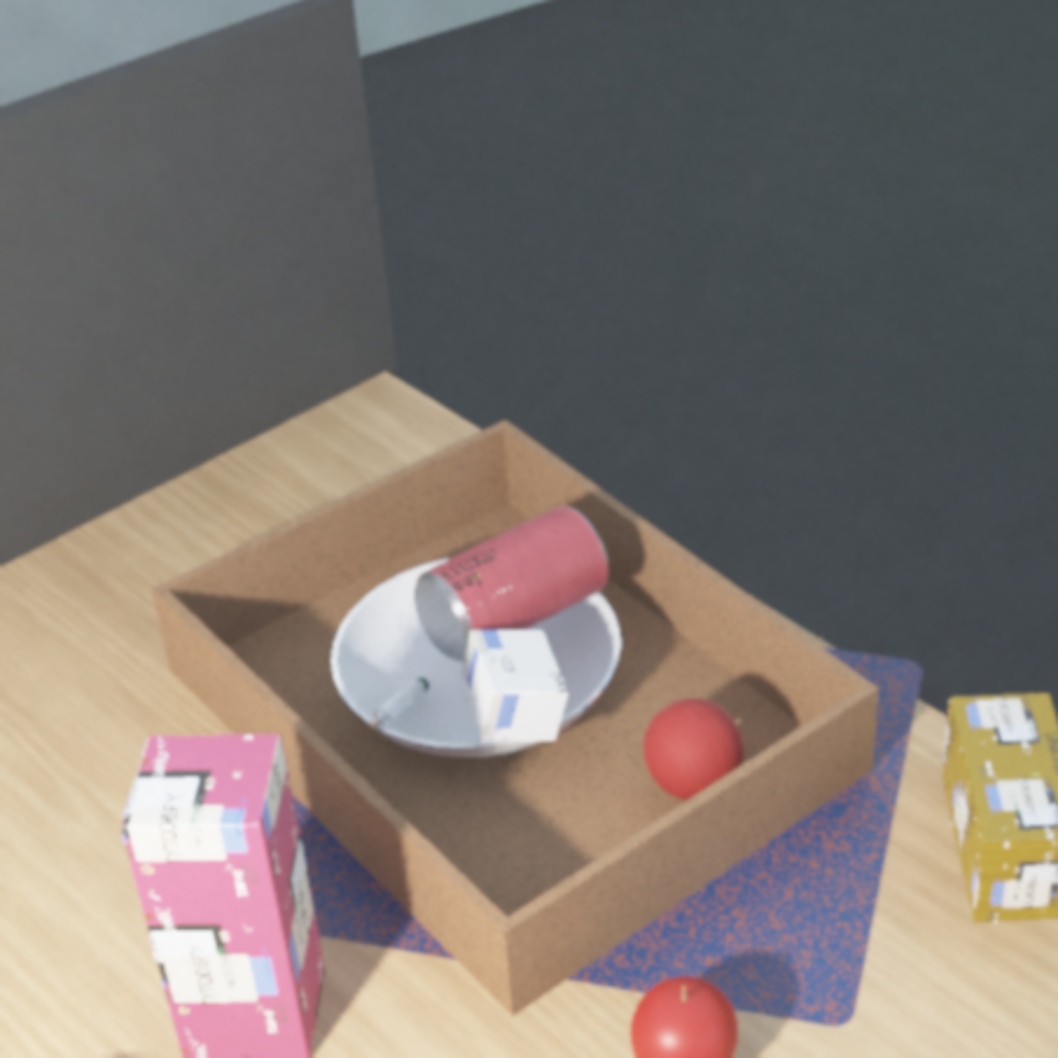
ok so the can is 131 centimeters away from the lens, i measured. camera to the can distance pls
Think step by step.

Depth ≈ 131.0 cm, as given
There's nothing to calculate: the depth is 131.0 cm.
